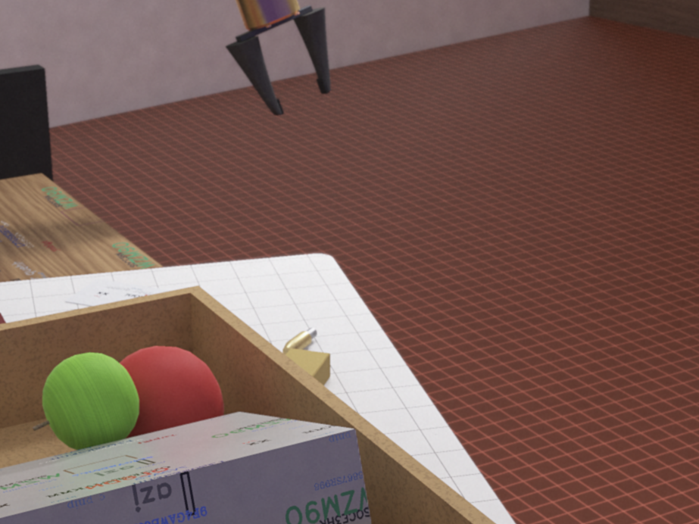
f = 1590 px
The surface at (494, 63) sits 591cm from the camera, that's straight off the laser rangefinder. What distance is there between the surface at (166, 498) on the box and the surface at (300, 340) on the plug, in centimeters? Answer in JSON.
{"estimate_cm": 53}
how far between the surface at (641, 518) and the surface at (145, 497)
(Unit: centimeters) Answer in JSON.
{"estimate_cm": 194}
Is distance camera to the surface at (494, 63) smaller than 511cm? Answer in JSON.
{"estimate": false}
